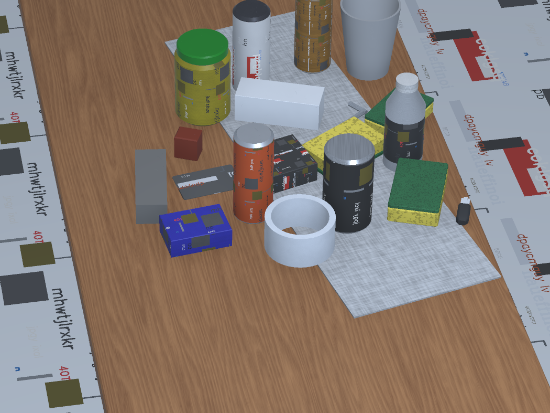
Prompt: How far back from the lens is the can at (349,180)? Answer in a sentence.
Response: The can at (349,180) is at a depth of 3.08 m.

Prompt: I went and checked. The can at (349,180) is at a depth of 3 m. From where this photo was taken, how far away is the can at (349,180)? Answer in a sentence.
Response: Relative to the camera, the can at (349,180) sits at a depth of 3 m.

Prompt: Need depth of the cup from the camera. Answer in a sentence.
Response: Seen from the camera, the cup lies at a depth of 3.27 m.

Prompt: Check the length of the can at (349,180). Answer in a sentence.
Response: The span of the can at (349,180) along its longest direction is 0.13 m.

